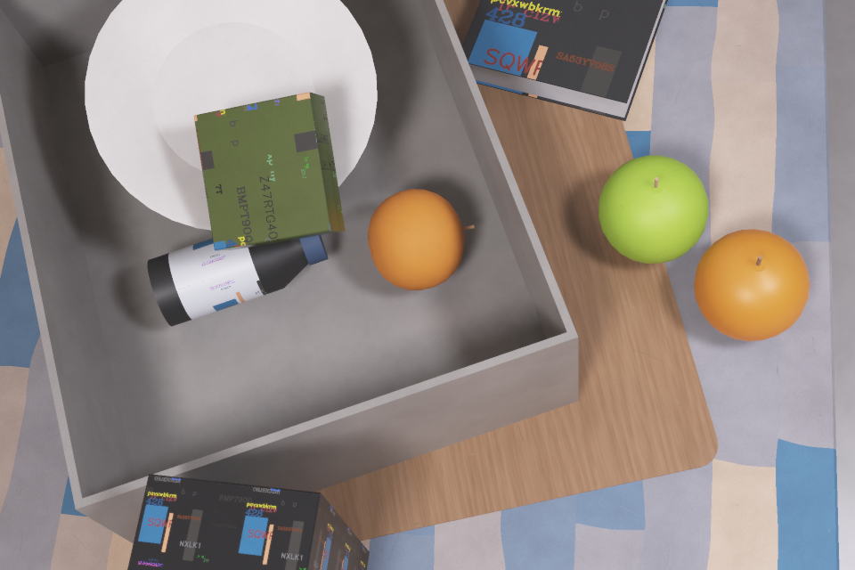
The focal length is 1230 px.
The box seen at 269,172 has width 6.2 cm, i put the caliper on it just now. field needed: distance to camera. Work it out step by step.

Physical size = 6.2 cm (from the question)
Edge pixels: (204, 181), (333, 161)
Size in pixels = √((333 − 204)² + (181 − 161)²) = 131 px
Distance = focal length × physical size ÷ size in pixels = 1230 × 6.2 ÷ 131 = 58.2 cm
